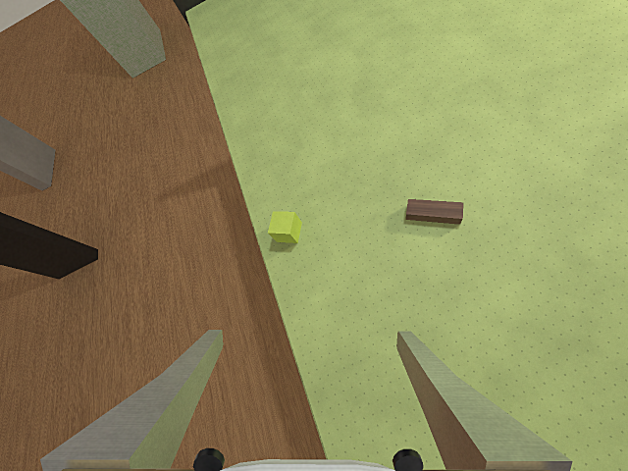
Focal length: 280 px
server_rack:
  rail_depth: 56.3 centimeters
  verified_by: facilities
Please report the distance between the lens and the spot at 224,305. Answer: About 107.4 centimeters
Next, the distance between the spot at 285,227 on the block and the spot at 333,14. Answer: About 45.7 centimeters
